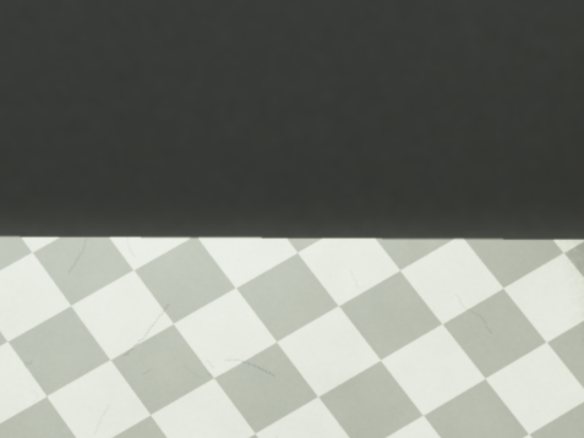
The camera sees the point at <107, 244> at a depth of 0.745 meters.
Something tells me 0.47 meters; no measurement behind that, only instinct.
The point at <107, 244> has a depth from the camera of 0.745 meters.
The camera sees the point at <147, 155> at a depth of 0.467 meters.
